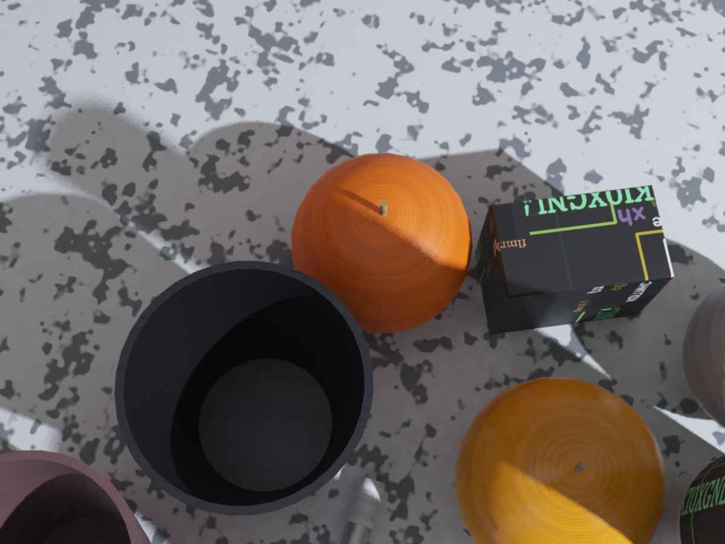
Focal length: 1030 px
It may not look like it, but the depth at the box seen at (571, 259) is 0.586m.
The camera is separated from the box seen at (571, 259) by 0.586m.
